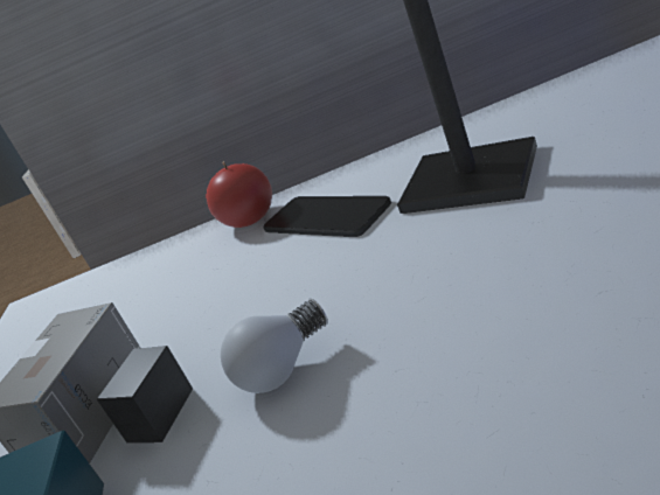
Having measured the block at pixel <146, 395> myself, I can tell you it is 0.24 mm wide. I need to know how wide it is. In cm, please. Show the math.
0.24 mm can't be right, so I'll go by the picture.
Depth ≈ 49.8 cm
Opposite edges: (116, 372), (177, 416)
Size in pixels = √((177 - 116)² + (416 - 372)²) = 75 px
Focal length ≈ 630 px
True size = depth · size in pixels / focal length = 49.8 · 75 / 630 = 5.9 cm
